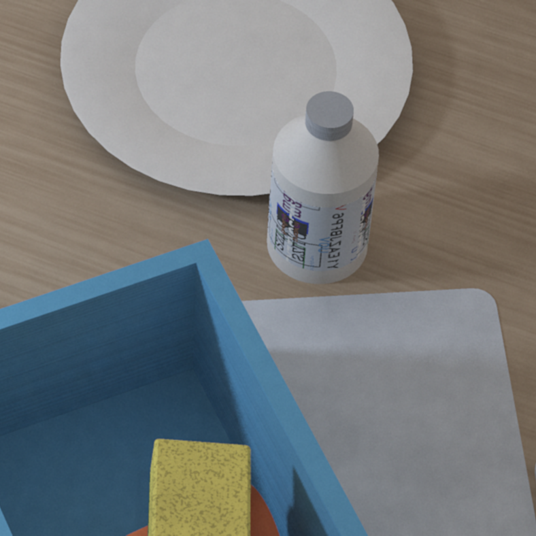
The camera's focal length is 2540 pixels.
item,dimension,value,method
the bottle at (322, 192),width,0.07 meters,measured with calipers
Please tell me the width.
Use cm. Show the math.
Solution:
Physical size ~ 7.0 cm, as given
There's nothing to calculate: the width is 7.0 cm.
